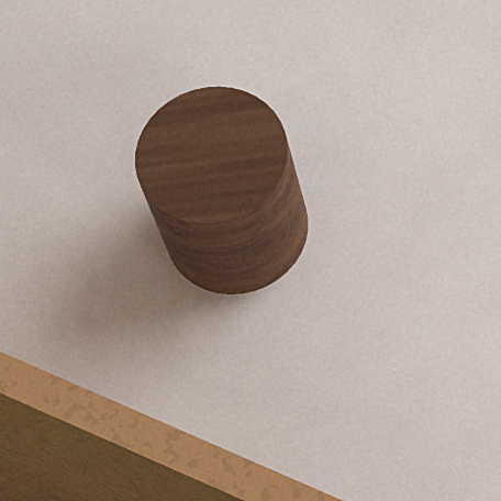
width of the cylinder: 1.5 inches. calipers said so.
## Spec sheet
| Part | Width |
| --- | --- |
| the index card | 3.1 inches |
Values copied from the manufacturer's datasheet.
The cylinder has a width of 1.5 inches.
